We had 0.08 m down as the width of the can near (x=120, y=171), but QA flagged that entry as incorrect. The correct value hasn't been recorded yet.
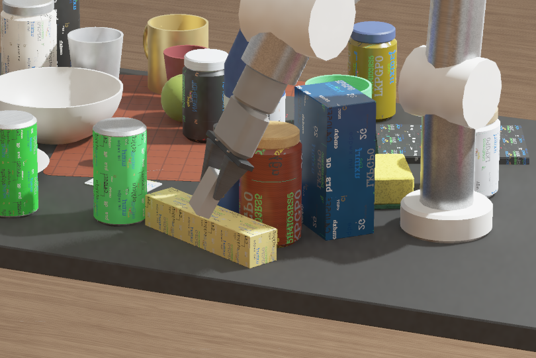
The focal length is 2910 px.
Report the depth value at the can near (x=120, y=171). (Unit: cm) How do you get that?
True size ≈ 6.5 cm
Edge pixels: (93, 172), (146, 172)
Size in pixels = 146 − 93 = 53 px
Distance from the camera = focal length × true size / size in pixels = 2910 × 6.5 / 53 = 356.9 cm
